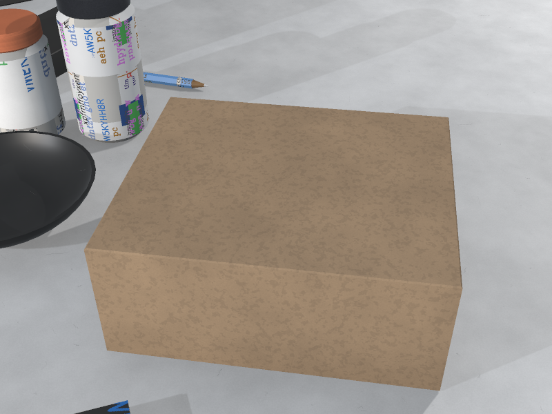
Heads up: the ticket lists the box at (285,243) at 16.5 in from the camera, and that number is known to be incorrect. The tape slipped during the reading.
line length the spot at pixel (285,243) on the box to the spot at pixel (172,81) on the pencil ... 14.1 in.
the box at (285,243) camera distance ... 14.7 in.
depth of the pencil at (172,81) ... 26.9 in.
